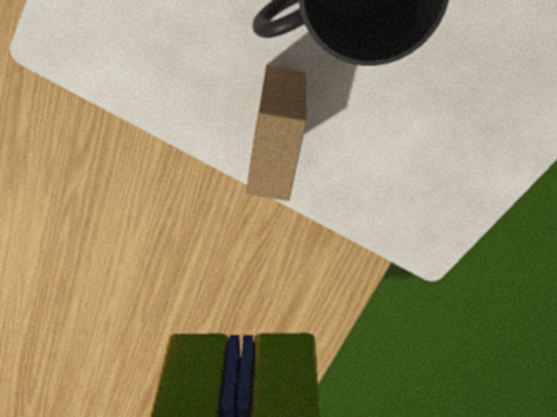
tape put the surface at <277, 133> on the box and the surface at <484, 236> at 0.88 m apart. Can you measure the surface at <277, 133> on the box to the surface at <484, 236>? 0.88 m
